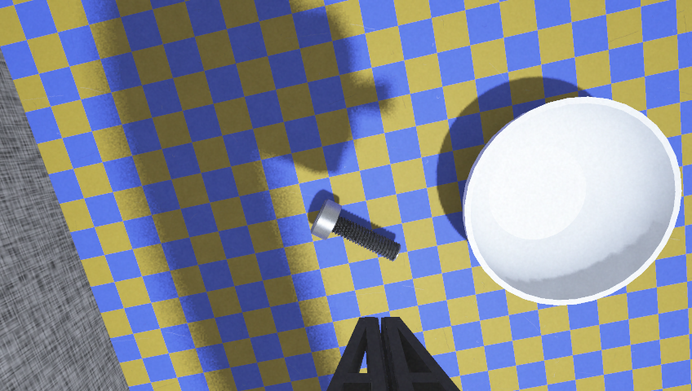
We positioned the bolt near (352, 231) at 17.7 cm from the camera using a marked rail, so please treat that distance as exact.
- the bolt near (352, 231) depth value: 17.7 cm.
